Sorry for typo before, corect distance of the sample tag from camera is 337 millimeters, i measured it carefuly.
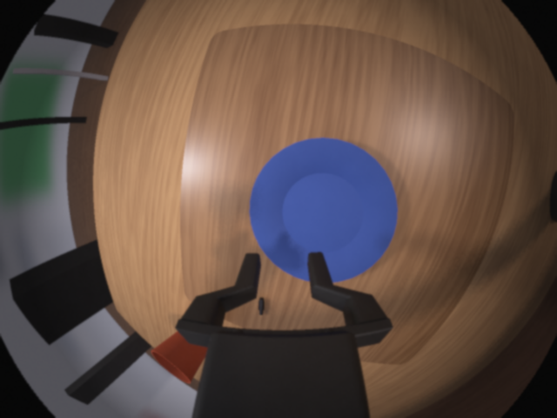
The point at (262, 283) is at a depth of 227 millimeters.
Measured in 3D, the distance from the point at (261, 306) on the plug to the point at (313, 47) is 313 millimeters.
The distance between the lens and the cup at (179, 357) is 199 millimeters.
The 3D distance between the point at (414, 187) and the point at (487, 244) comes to 144 millimeters.
